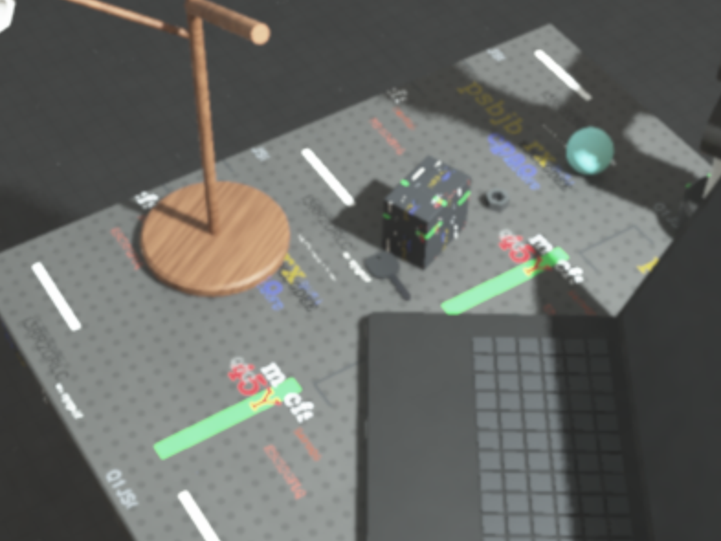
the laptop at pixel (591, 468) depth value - 104 centimetres
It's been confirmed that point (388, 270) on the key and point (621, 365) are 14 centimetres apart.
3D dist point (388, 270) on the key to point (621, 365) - 14 centimetres
